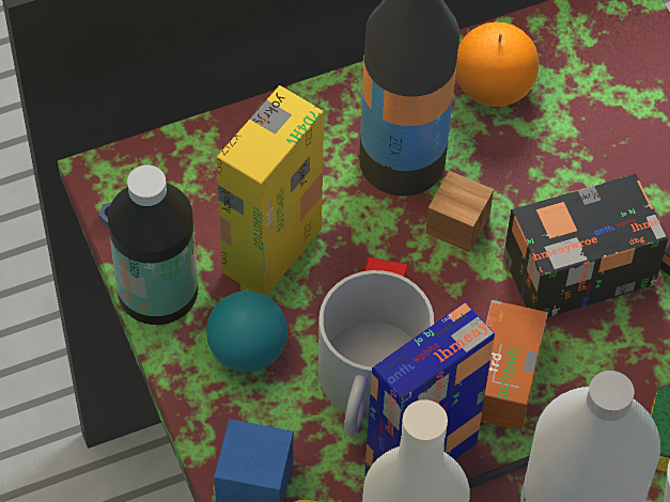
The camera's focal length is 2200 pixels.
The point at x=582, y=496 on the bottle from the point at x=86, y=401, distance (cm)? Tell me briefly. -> Estimated: 102 centimetres.
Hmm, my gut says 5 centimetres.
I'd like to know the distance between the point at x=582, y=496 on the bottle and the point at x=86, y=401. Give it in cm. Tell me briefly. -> approx 102 centimetres
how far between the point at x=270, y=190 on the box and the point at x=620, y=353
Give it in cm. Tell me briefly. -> Around 34 centimetres, point to point.
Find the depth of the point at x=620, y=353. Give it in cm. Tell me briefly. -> Maybe 184 centimetres.
